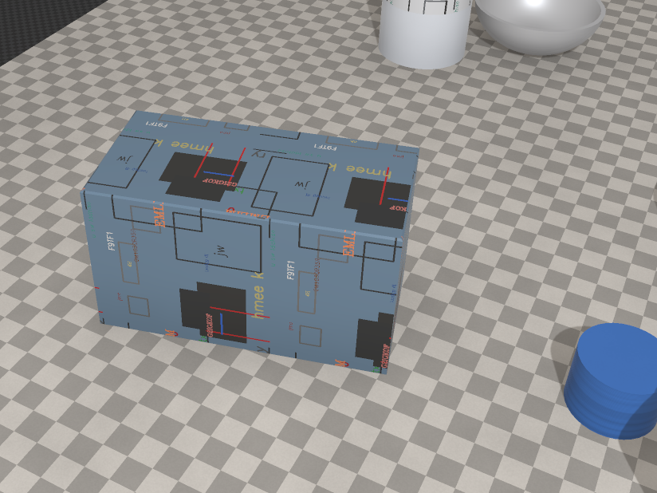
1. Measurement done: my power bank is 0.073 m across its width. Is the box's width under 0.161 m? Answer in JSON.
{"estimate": true}
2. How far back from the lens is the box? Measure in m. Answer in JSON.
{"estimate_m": 0.348}
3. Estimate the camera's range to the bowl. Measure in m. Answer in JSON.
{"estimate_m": 0.643}
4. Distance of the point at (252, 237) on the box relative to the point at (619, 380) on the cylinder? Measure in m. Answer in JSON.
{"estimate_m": 0.153}
